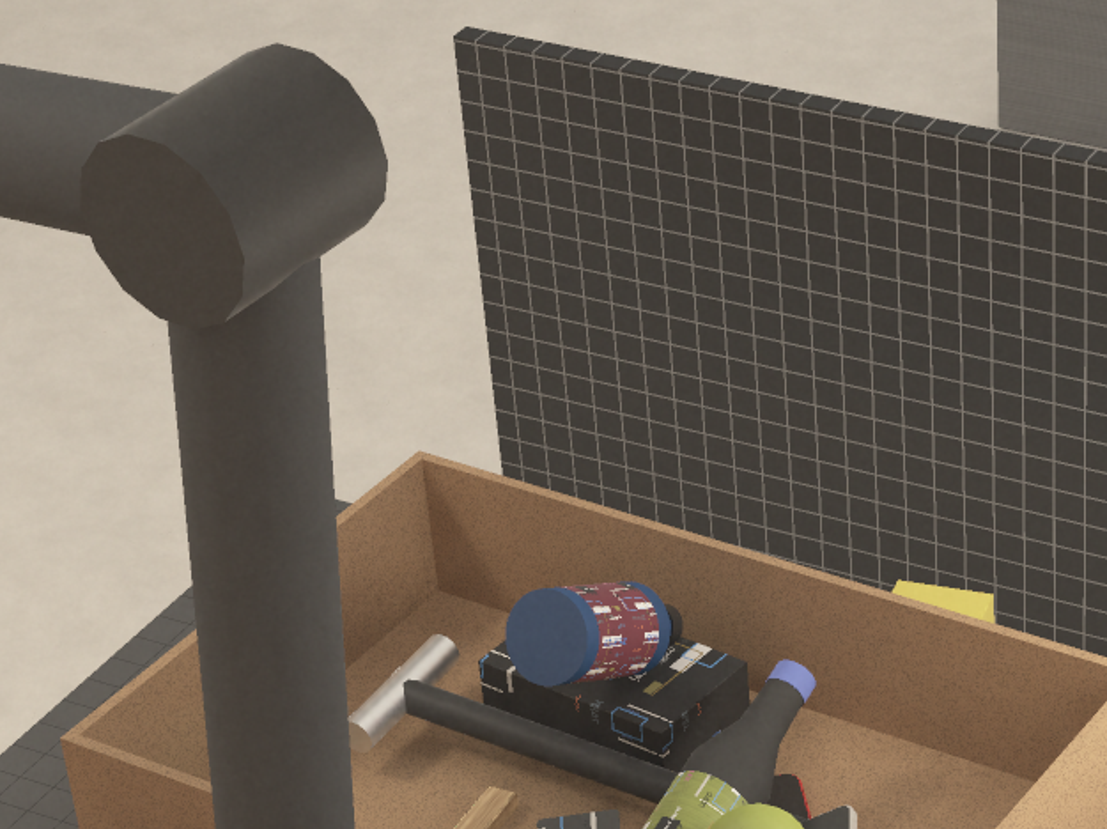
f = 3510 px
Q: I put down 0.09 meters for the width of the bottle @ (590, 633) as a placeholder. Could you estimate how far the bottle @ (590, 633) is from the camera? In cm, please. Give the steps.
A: Actual size ≈ 6.3 cm
Endpoints: (589, 585), (599, 679)
Size in the image = √((599 − 589)² + (679 − 585)²) = 95 px
Depth = focal length × actual size / size in the image = 3510 × 6.3 / 95 = 232.8 cm
